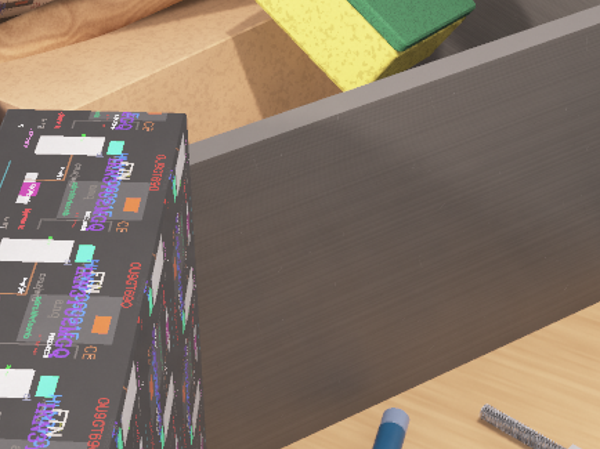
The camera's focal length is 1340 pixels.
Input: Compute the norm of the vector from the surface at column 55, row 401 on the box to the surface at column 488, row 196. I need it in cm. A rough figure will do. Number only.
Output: 31
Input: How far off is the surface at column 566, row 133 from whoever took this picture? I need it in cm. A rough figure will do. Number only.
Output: 60
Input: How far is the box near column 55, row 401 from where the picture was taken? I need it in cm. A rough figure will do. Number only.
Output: 32
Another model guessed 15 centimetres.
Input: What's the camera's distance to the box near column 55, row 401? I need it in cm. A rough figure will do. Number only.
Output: 32
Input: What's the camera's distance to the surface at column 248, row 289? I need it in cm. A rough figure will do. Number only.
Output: 54
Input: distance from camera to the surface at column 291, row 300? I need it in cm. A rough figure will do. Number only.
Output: 56
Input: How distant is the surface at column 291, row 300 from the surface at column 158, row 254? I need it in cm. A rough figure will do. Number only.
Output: 19
